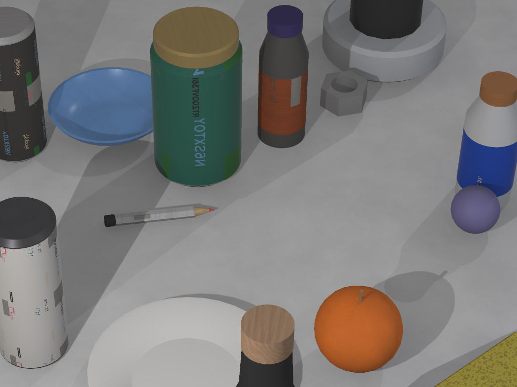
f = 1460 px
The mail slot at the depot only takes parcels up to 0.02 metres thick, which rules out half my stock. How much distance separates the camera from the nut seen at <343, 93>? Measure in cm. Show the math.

Actual size ~ 4.1 cm
Edge pixels: (320, 91), (366, 95)
Apparent size = sqrt((366 - 320)**2 + (95 - 91)**2) = 46 px
Depth = focal length * actual size / apparent size = 1460 * 4.1 / 46 = 130.1 cm
